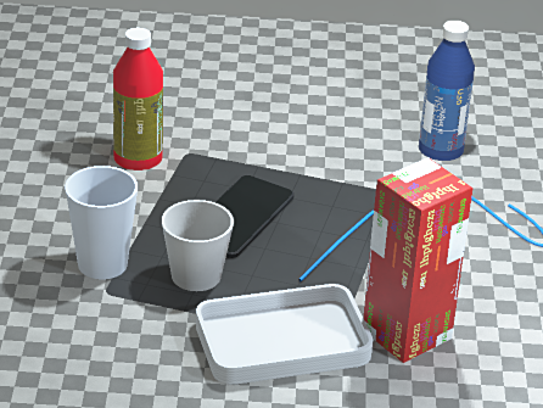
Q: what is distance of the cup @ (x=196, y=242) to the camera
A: 1.87 m
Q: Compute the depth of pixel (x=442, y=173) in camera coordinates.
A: 1.78 m
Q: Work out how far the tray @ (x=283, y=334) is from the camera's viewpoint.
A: 1.87 m
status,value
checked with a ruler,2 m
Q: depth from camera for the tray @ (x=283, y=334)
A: 2 m
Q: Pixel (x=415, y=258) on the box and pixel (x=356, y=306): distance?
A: 0.16 m
